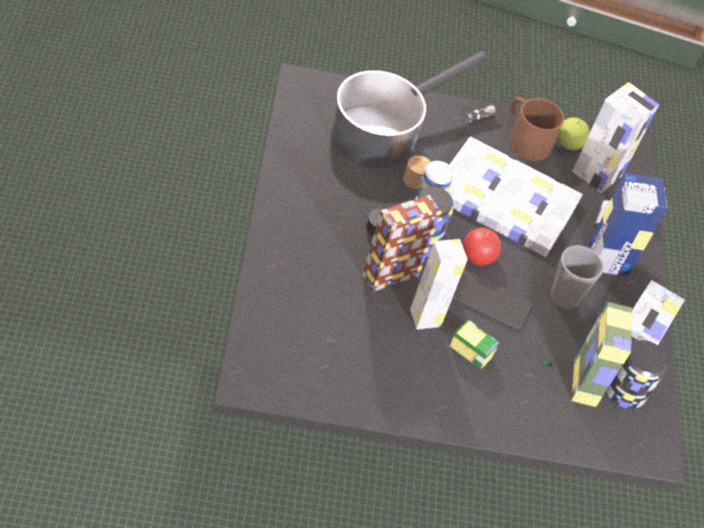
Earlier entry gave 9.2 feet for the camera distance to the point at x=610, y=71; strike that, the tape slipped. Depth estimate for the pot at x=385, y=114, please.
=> 7.7 feet
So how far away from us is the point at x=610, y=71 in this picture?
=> 12.1 feet
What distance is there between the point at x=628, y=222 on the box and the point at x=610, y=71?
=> 5.6 feet
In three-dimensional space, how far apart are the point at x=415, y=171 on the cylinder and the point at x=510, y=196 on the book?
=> 0.6 feet
